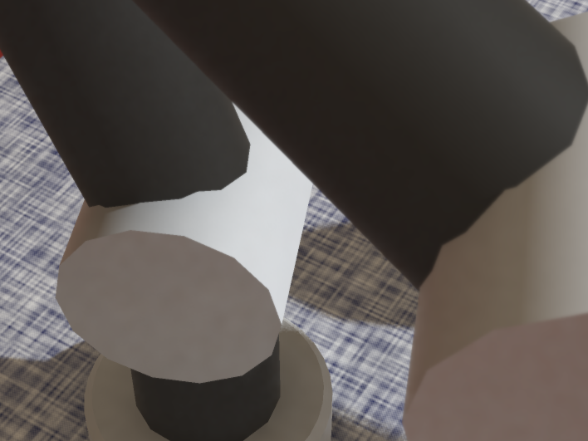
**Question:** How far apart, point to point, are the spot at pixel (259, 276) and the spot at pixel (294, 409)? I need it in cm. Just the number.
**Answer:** 13.8

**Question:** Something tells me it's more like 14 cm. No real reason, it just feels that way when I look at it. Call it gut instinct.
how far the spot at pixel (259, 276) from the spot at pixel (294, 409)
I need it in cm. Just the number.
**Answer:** 13.8

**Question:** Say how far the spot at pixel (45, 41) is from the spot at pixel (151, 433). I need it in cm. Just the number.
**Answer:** 22.2

